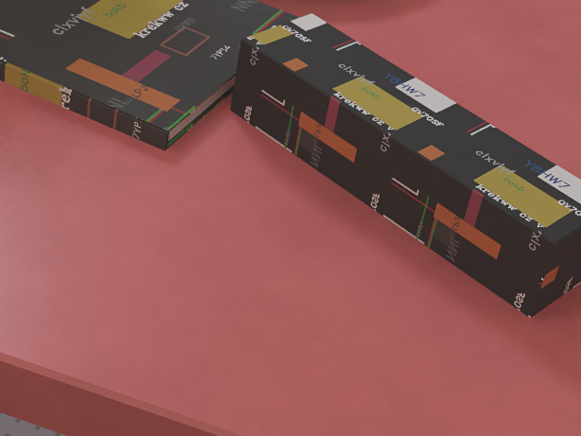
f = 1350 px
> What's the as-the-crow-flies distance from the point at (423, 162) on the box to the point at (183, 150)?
4.5 inches
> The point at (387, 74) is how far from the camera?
23.9 inches
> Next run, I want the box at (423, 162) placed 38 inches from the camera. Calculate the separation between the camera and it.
22.1 inches
